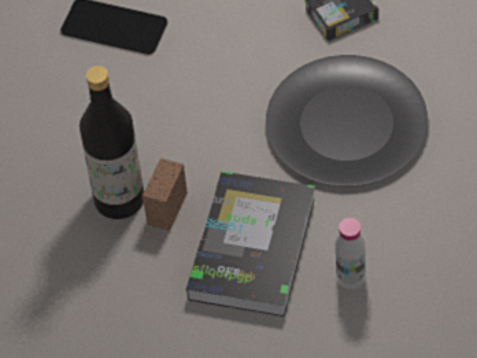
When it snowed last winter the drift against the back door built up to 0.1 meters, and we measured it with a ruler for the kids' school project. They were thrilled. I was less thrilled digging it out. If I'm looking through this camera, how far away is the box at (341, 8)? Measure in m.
roughly 3.09 meters
